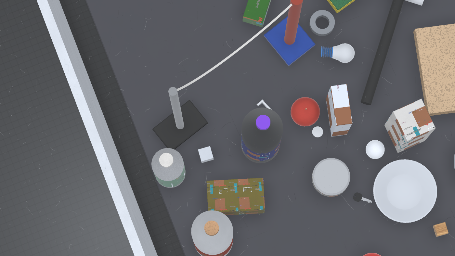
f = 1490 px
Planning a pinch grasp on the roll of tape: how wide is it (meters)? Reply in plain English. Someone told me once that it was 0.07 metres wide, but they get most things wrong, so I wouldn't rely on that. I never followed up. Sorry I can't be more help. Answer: I'd estimate 0.06 metres.
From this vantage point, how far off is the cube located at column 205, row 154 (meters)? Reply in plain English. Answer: Depth: 3.36 metres.
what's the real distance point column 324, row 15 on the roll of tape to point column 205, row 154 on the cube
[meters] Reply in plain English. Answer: It's about 0.42 metres.
